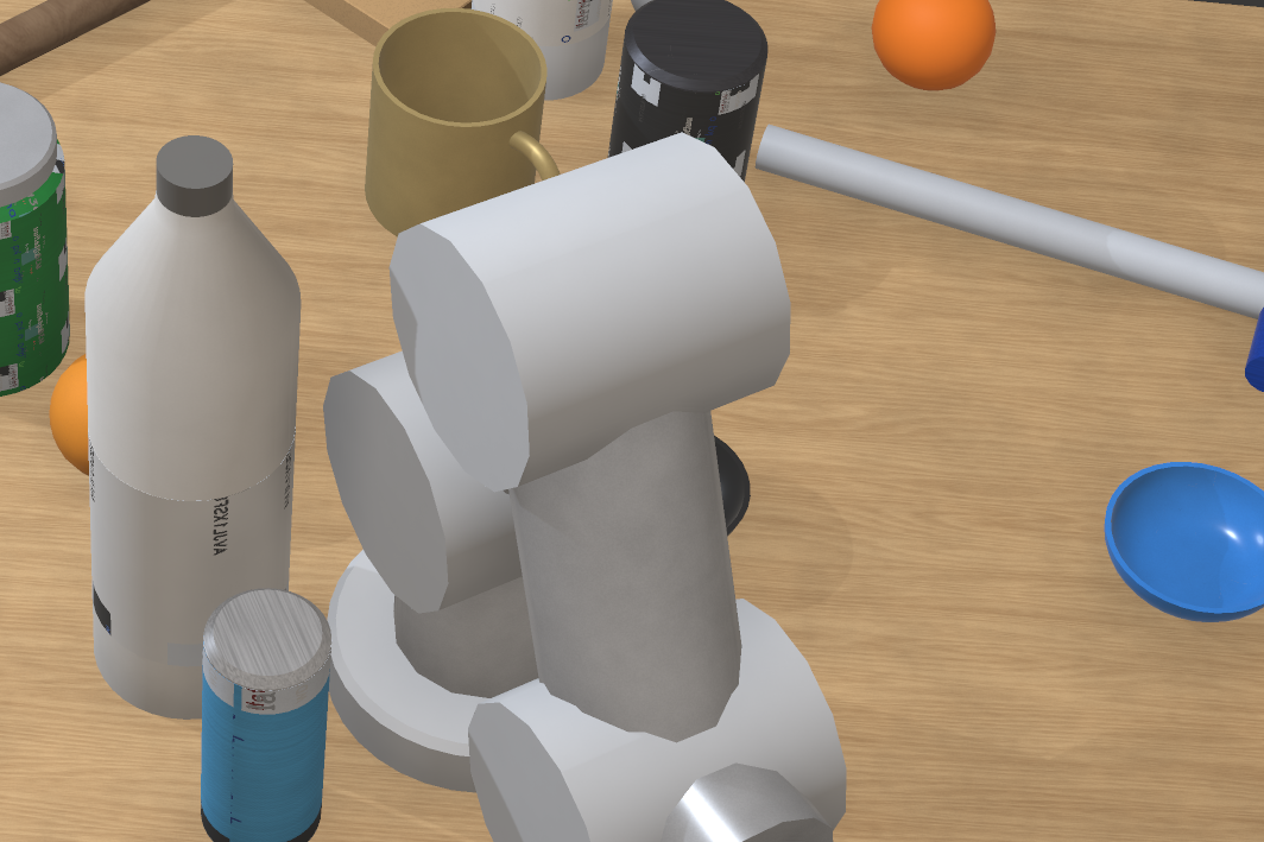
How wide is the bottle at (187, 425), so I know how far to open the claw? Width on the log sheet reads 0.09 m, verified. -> 0.09 m
